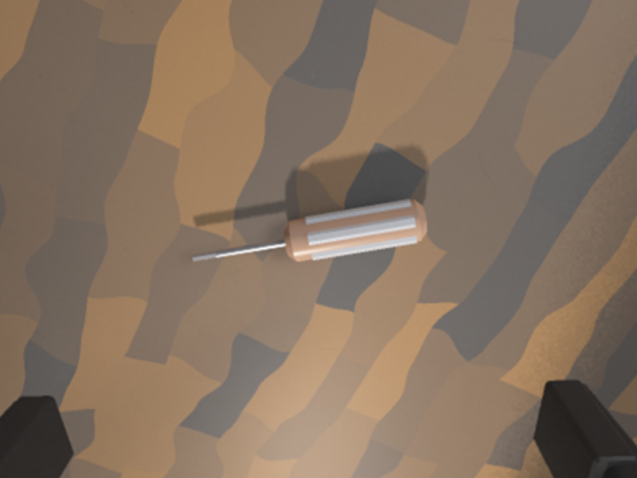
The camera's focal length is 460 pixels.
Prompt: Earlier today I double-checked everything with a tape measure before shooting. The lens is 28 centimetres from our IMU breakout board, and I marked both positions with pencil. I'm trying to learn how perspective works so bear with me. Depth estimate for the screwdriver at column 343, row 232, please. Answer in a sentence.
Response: The camera sees the screwdriver at column 343, row 232 at a depth of 18 centimetres.

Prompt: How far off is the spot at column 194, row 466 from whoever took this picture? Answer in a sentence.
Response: The distance from the camera to the spot at column 194, row 466 is 25.9 centimetres.

